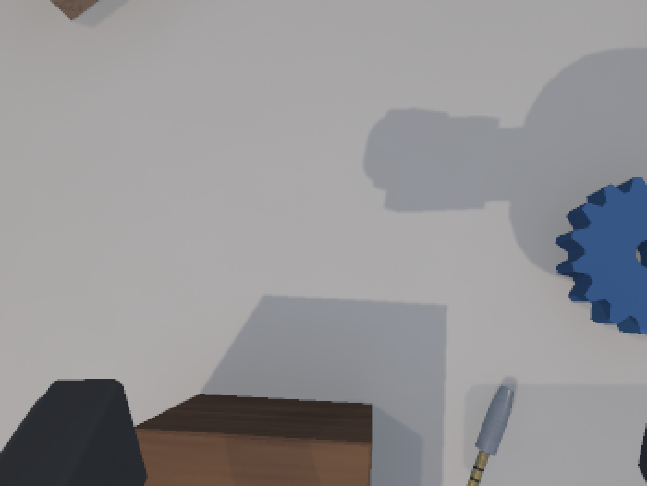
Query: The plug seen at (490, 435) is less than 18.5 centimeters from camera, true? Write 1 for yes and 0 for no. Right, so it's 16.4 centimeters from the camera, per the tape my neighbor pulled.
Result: 1
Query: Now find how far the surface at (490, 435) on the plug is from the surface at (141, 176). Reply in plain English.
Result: I get 12.7 centimeters.
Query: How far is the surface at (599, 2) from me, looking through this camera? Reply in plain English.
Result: The depth is 17.9 centimeters.
